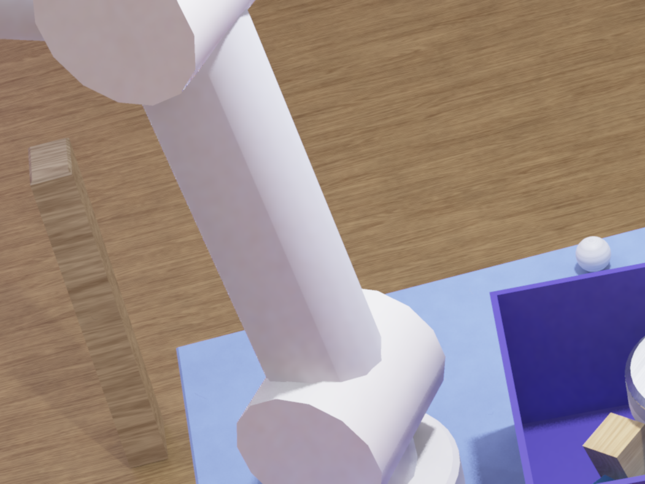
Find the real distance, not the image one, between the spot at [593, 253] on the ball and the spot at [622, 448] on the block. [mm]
~258 millimeters
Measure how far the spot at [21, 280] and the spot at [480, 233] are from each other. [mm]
Roughly 758 millimeters in a straight line.
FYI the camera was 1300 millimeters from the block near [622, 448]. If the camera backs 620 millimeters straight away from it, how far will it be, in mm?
Going by the figure you gave, it's 1920 millimeters.
